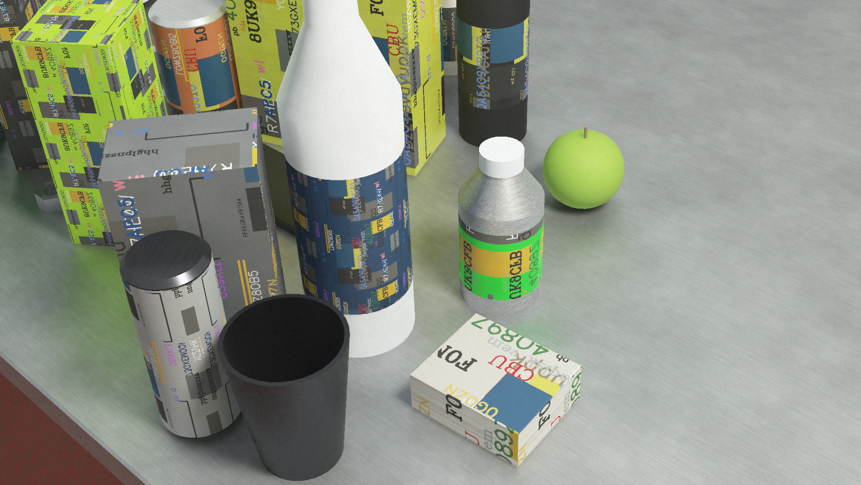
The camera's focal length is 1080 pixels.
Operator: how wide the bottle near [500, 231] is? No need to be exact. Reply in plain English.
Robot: It's about 6cm across.
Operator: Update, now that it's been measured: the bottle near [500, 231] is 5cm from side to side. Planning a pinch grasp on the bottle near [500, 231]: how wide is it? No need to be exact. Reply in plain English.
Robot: 5cm
